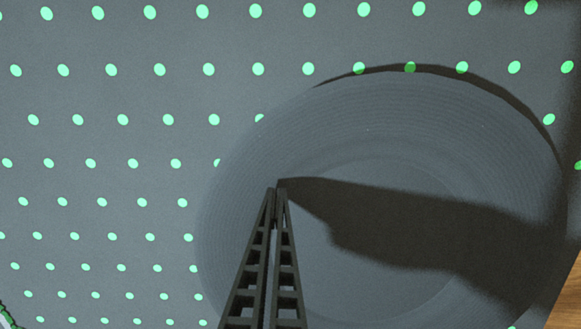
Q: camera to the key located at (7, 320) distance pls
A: about 19.7 cm
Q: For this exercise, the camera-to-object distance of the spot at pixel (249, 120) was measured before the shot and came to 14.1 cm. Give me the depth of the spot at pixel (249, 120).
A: 14.1 cm
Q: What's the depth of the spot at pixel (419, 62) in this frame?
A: about 12.8 cm
